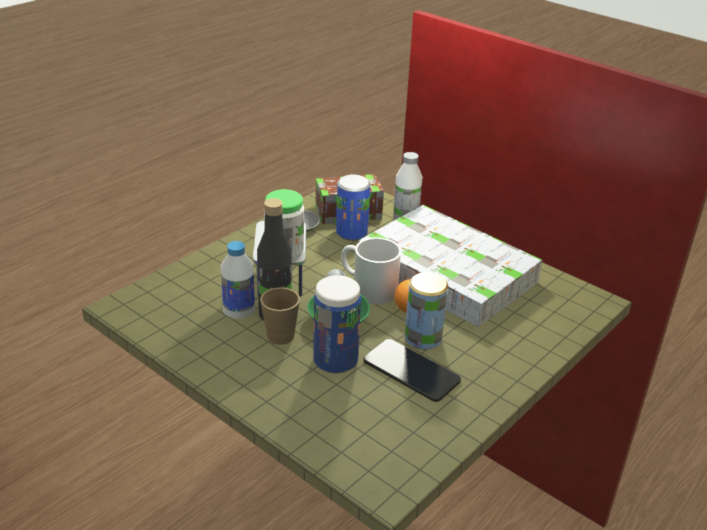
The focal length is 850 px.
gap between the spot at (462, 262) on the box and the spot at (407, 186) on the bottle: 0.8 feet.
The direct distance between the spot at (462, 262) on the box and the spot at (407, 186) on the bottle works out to 0.8 feet.
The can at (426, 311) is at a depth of 5 feet.
